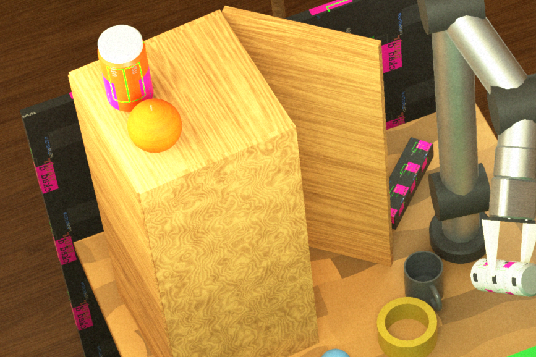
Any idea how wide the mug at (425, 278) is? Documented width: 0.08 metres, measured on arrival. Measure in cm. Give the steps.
Real size: about 8.0 cm (given)
Answer: 8.0 cm
